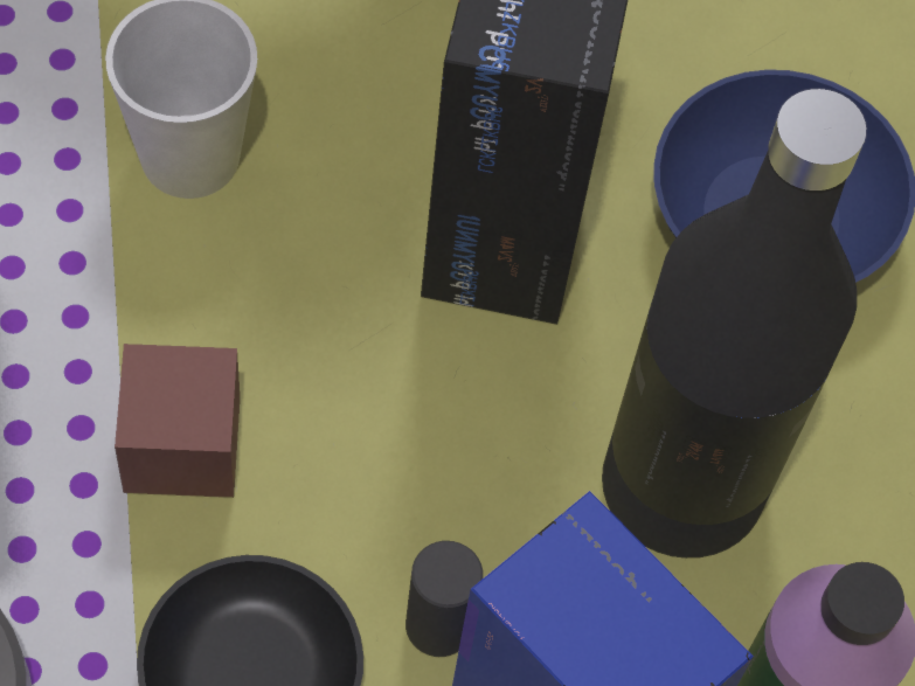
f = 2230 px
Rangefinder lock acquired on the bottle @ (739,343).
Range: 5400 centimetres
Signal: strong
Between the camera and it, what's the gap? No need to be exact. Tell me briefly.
I think there's been a mix-up: it looks like 84 centimetres, not 5400 centimetres.

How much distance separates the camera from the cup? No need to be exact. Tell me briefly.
It's about 108 centimetres away.

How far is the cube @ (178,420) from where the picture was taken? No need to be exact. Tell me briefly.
98 centimetres or so.

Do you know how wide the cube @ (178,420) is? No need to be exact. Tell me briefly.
Probably around 5 centimetres.

